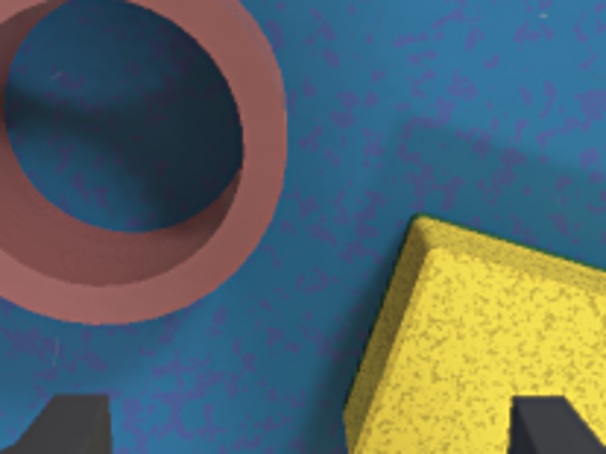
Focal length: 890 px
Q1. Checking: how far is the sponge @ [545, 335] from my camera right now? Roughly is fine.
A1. 25 cm

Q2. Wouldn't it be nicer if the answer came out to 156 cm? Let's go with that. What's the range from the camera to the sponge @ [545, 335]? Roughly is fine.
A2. 25 cm

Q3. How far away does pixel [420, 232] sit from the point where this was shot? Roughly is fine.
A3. 27 cm

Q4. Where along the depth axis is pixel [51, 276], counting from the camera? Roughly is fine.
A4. 24 cm

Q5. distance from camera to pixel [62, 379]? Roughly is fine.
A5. 30 cm

